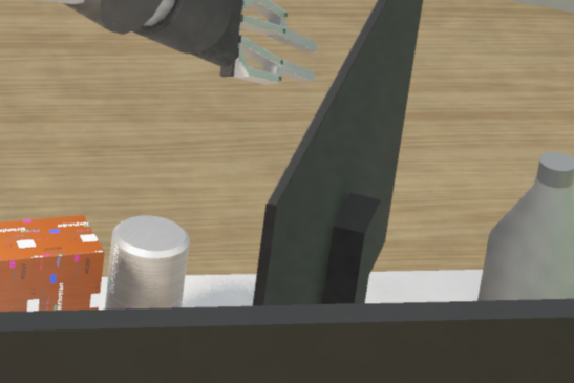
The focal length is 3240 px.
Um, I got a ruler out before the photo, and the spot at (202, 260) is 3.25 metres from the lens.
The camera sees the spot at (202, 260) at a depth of 3.25 metres.
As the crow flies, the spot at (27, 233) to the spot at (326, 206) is 0.23 metres.
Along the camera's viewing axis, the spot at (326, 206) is 1.77 metres out.
